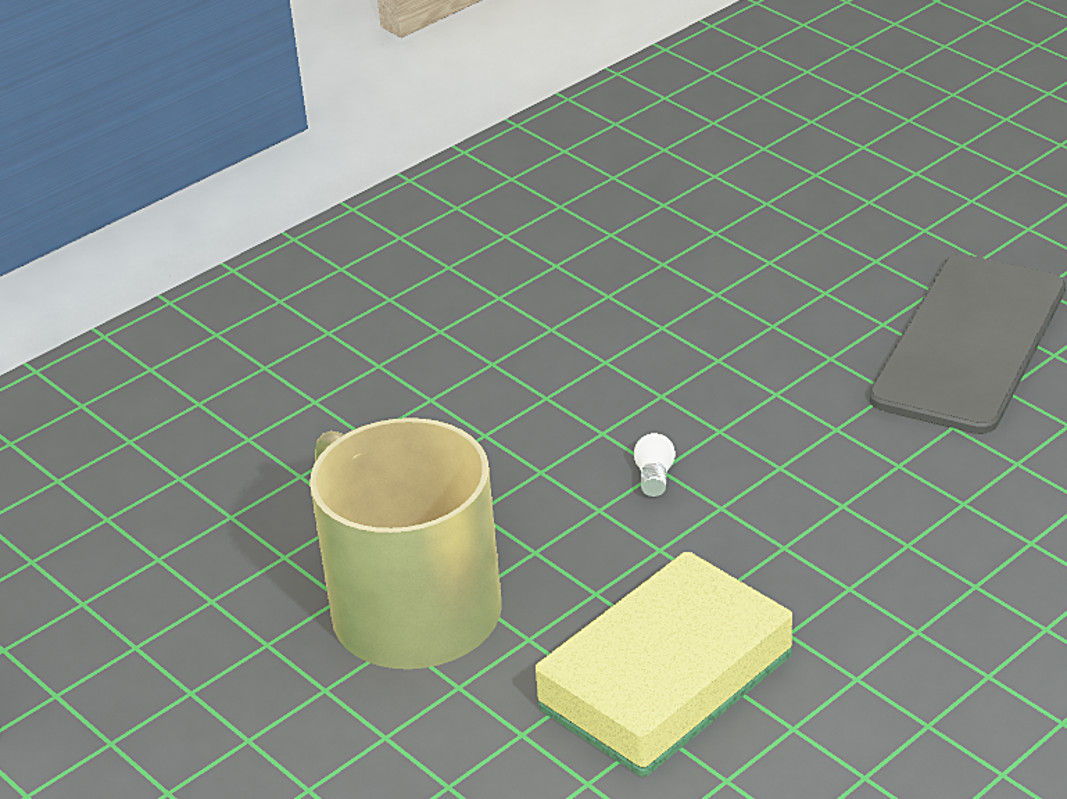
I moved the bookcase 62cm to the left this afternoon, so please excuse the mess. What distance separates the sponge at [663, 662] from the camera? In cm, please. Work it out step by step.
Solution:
Physical size: about 7.8 cm
Edge pixels: (618, 603), (714, 719)
Apparent size = sqrt((714 - 618)^2 + (719 - 603)^2) = 151 px
Focal length: about 2330 px
Distance from the camera = focal length * physical size / apparent size = 2330 * 7.8 / 151 = 120.4 cm
